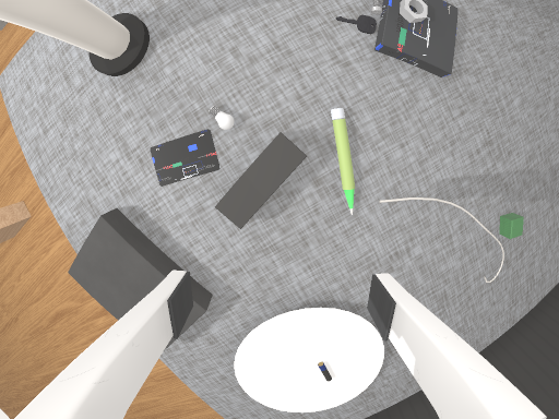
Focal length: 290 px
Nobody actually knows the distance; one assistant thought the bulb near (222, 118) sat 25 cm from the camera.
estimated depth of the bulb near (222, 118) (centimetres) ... 32.2
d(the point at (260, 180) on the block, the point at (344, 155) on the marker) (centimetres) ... 10.7
